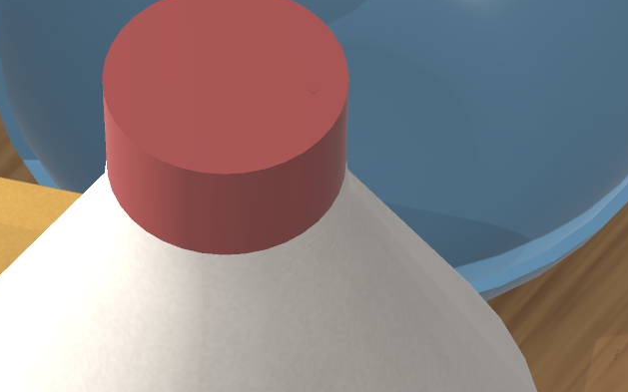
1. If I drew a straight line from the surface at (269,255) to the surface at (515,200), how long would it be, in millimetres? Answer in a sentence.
As the crow flies, the surface at (269,255) to the surface at (515,200) is 375 mm.
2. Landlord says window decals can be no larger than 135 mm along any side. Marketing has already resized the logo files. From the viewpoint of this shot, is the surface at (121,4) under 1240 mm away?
yes
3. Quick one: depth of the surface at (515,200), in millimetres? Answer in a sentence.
The z-distance from the camera to the surface at (515,200) is 815 mm.
